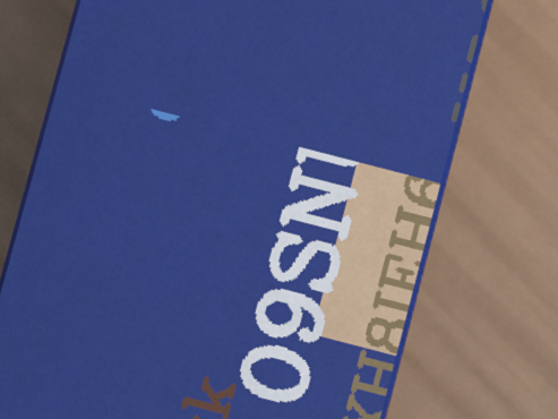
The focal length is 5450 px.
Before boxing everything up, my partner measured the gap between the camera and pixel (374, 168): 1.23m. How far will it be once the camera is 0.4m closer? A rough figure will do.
0.83m
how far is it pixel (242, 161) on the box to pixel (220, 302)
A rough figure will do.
0.03m
